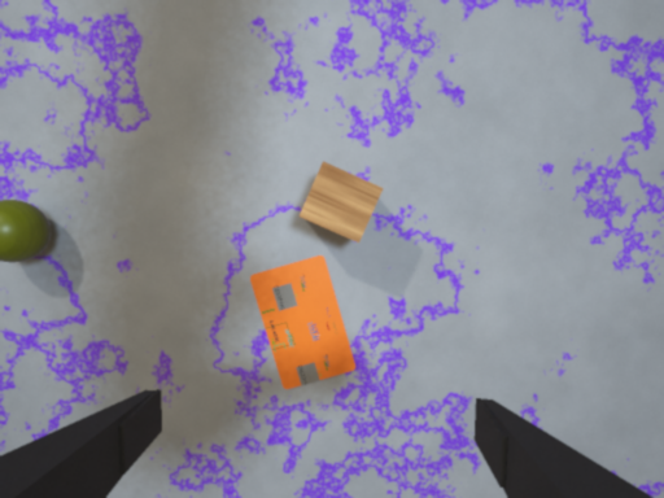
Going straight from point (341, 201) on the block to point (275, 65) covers 11 cm.
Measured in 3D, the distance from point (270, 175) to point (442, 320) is 16 cm.
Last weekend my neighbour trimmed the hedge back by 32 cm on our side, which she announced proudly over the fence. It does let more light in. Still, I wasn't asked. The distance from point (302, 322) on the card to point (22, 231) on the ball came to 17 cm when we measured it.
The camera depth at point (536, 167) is 26 cm.
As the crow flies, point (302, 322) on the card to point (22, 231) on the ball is 17 cm.
